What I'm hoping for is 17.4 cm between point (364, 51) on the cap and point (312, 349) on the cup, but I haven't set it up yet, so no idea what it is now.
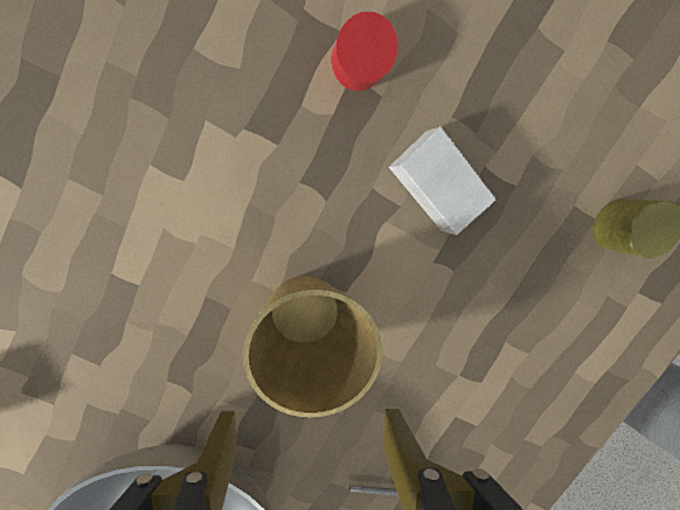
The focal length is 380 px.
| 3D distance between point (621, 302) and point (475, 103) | 19.9 cm. |
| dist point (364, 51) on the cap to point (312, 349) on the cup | 19.4 cm. |
